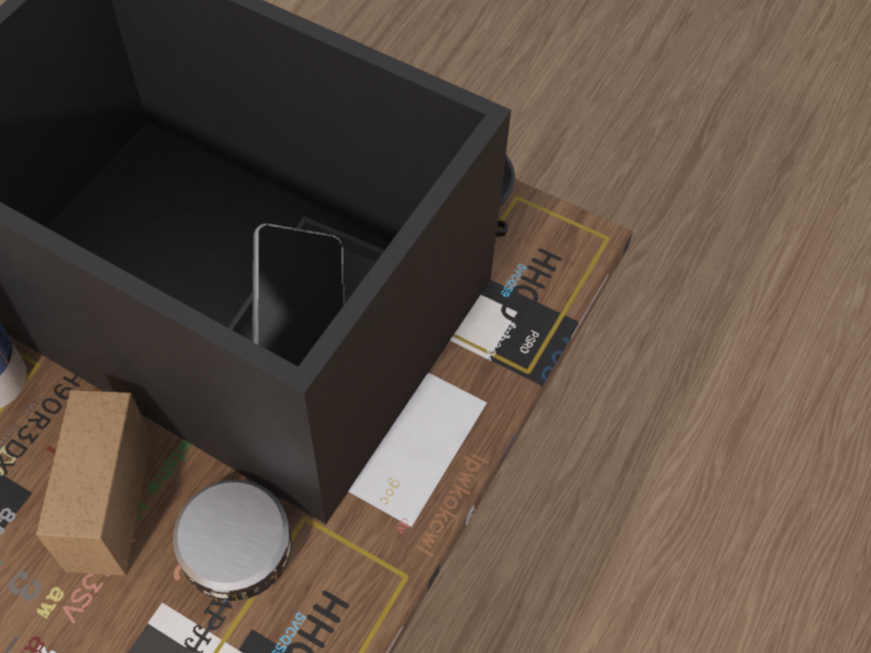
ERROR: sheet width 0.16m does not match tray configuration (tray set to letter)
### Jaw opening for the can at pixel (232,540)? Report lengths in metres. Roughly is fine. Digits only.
0.08

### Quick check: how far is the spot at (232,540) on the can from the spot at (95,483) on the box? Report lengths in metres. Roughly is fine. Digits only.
0.11

